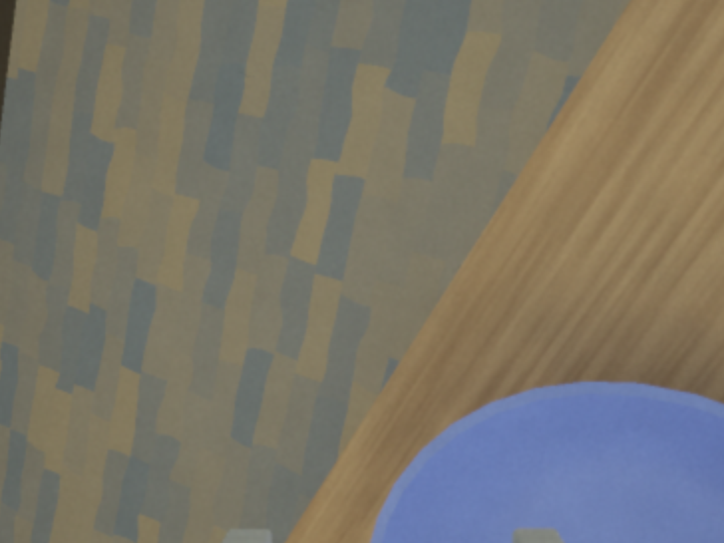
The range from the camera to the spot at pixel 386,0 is 8.7 in.
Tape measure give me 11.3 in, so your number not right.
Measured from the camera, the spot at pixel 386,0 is 11.3 in away.
